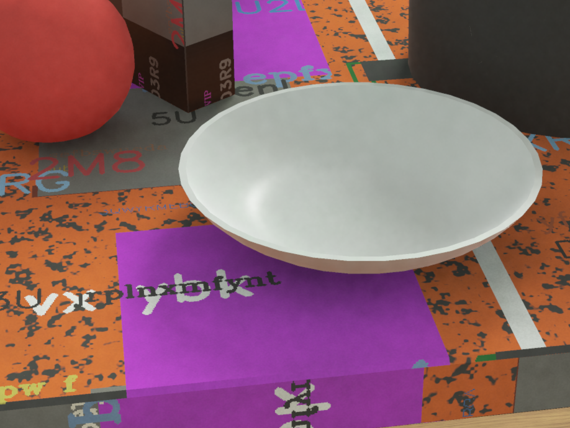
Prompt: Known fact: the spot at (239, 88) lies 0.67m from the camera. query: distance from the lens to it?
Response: 0.67m.

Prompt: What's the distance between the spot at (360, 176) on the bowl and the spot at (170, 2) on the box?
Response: Around 0.127m.

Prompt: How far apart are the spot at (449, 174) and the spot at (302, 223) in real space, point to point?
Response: Around 0.075m.

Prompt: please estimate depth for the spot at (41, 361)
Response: Around 0.48m.

